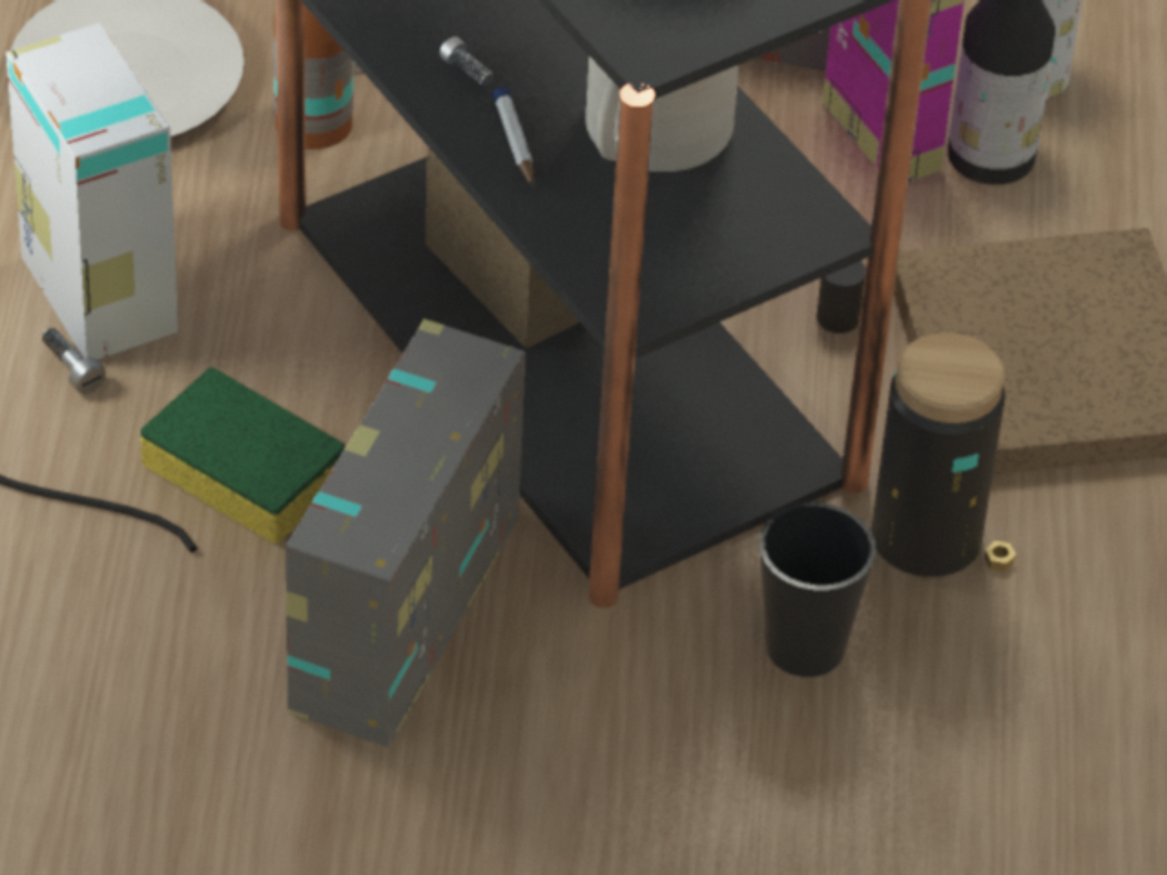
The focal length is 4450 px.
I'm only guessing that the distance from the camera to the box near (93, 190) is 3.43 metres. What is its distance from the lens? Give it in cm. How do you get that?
Actual span ≈ 21.0 cm
Edge pixels: (83, 27), (107, 354)
Span in pixels = √((107 − 83)² + (354 − 27)²) = 328 px
Distance = focal length × actual span / span in pixels = 4450 × 21.0 / 328 = 284.9 cm
